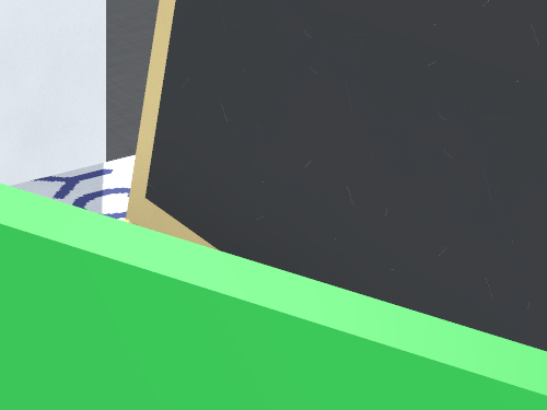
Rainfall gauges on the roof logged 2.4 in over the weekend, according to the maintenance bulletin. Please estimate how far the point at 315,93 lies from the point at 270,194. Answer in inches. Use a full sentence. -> The straight-line distance between the point at 315,93 and the point at 270,194 is 1.4 in.
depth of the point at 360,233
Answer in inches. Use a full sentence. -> The camera is separated from the point at 360,233 by 43.5 in.
